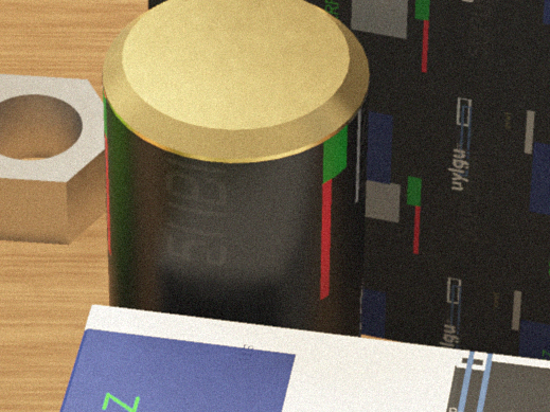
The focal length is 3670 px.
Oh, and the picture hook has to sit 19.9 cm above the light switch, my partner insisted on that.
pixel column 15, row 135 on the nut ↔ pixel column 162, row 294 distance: 17.2 cm
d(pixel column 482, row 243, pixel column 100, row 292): 9.8 cm
